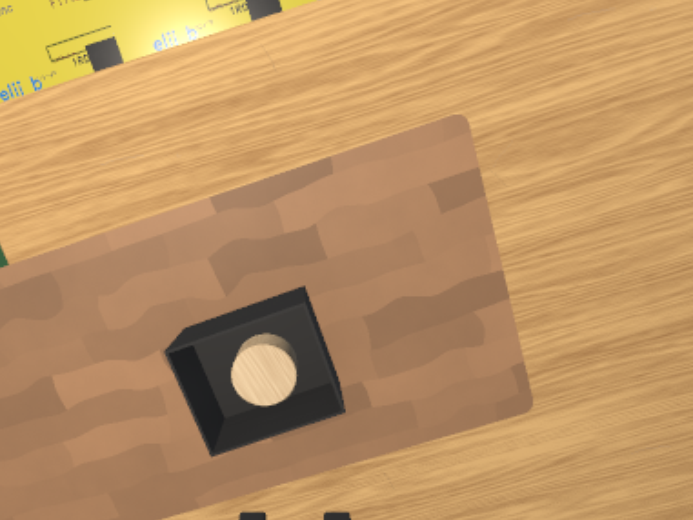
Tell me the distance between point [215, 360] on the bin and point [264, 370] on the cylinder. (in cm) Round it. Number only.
5
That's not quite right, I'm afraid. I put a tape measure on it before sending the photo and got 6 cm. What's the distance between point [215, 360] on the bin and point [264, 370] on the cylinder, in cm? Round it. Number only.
6
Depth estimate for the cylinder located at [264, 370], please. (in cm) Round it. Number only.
41
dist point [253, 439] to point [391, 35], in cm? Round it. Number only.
35
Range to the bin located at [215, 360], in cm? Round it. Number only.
44
